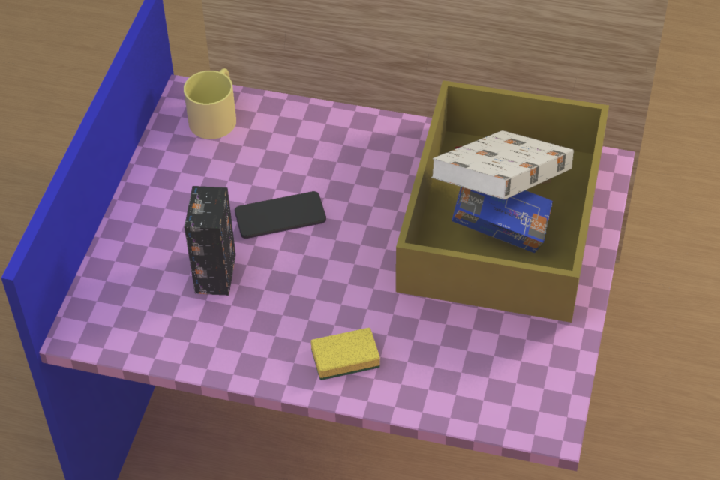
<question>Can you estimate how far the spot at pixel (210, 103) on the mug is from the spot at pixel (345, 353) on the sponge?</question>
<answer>0.57 metres</answer>
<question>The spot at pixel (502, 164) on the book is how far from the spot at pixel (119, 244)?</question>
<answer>0.68 metres</answer>
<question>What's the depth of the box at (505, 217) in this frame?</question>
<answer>2.52 metres</answer>
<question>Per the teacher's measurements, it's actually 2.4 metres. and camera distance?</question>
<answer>2.4 metres</answer>
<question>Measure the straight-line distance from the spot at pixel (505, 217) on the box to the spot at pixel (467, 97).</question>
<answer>0.27 metres</answer>
